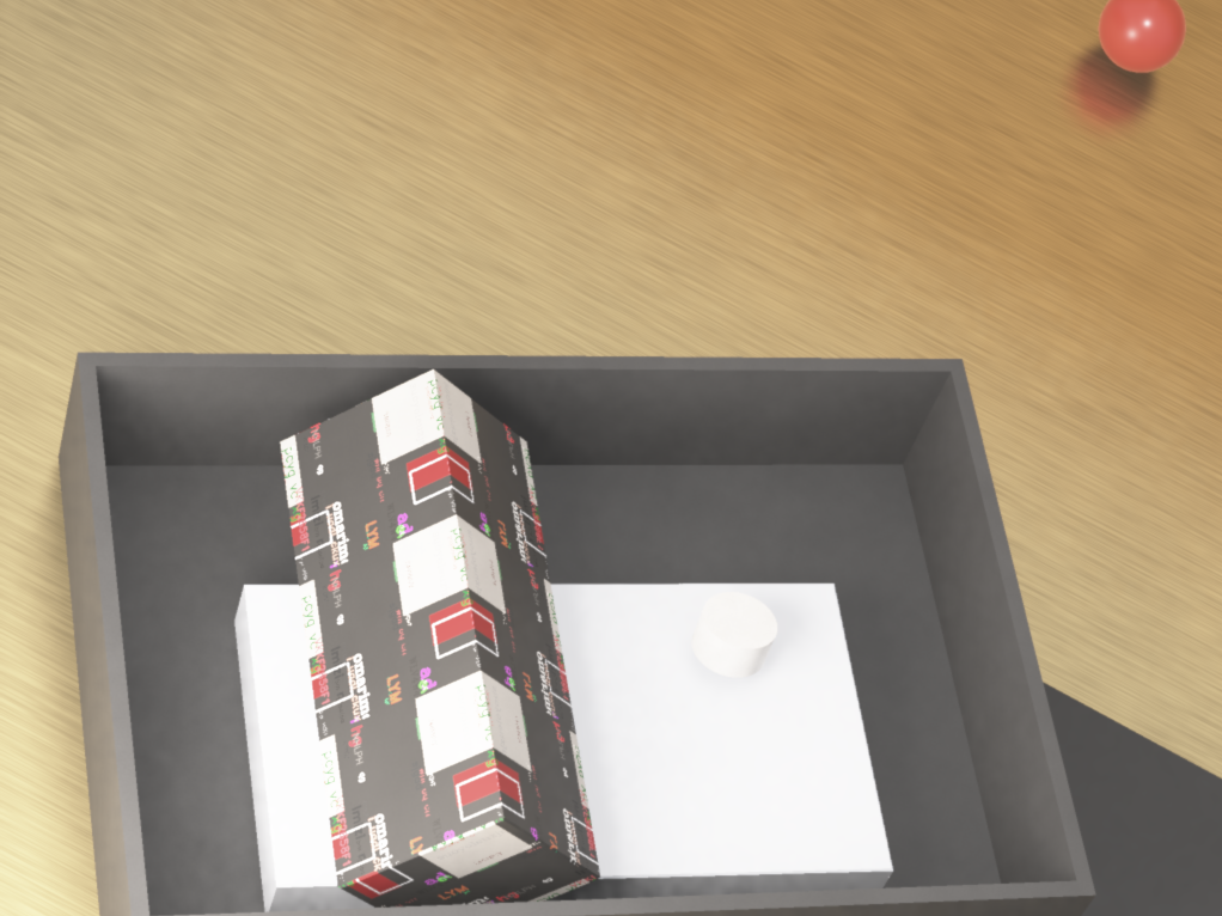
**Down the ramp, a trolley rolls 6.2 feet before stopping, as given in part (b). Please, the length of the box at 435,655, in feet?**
0.7 feet or so.

